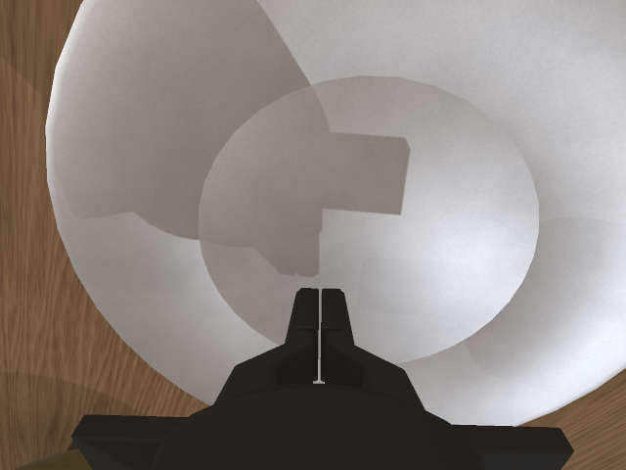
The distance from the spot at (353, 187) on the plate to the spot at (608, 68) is 7.7 centimeters.
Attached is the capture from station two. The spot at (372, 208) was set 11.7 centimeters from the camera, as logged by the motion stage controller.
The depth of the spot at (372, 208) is 11.7 centimeters.
